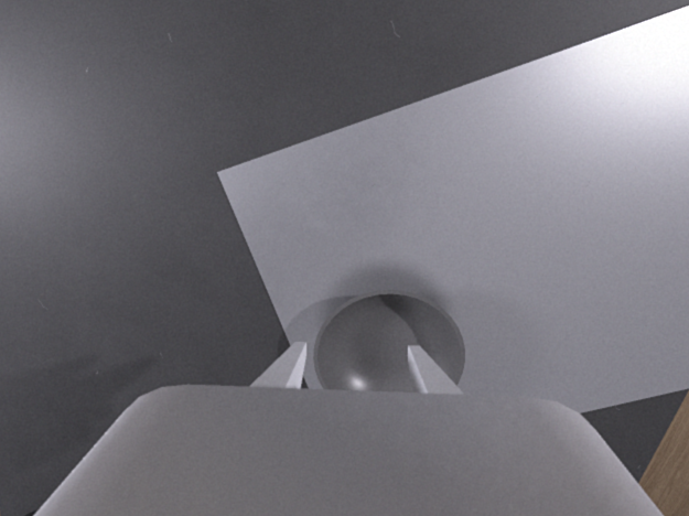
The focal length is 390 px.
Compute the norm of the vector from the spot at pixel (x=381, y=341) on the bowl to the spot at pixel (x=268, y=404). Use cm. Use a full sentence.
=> Measured in 3D, the distance from the spot at pixel (x=381, y=341) on the bowl to the spot at pixel (x=268, y=404) is 23.8 centimetres.
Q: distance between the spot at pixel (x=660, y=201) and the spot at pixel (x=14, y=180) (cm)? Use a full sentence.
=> The segment joining the spot at pixel (x=660, y=201) and the spot at pixel (x=14, y=180) has a length of 45.2 centimetres.
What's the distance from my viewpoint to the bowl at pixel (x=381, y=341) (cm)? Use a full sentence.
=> The bowl at pixel (x=381, y=341) is at a depth of 30.2 centimetres.
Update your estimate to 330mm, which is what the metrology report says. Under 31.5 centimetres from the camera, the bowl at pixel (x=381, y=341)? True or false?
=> False
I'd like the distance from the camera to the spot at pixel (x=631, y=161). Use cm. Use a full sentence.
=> The spot at pixel (x=631, y=161) has a depth from the camera of 28 centimetres.
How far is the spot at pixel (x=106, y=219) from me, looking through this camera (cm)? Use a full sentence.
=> Relative to the camera, the spot at pixel (x=106, y=219) sits at a depth of 31.4 centimetres.
